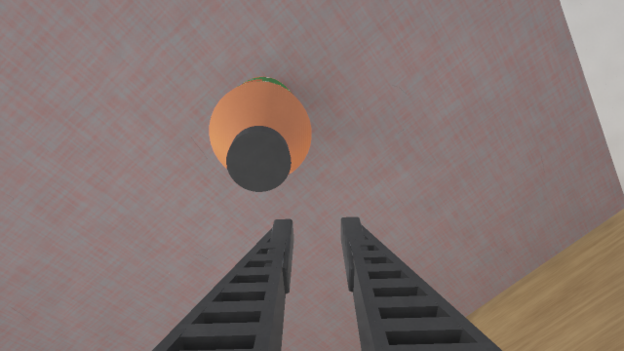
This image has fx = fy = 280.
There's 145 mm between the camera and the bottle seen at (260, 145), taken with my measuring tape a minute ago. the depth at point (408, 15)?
The scene depth at point (408, 15) is 331 mm.

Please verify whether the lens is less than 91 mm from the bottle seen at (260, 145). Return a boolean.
false

